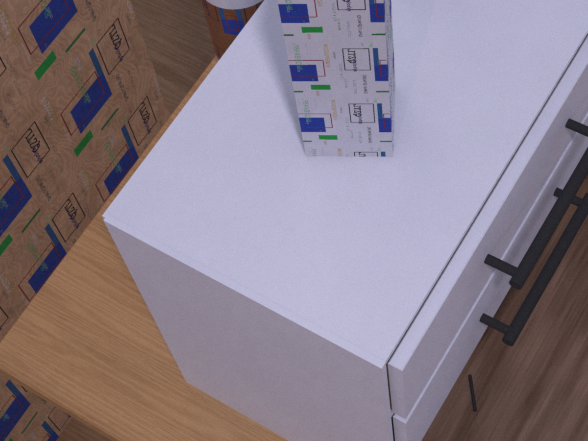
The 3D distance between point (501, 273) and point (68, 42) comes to 85 centimetres.
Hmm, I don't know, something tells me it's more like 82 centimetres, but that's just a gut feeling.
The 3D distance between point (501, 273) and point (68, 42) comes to 85 centimetres.
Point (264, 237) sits 90.2 centimetres from the camera.
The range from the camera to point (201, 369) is 114.7 centimetres.
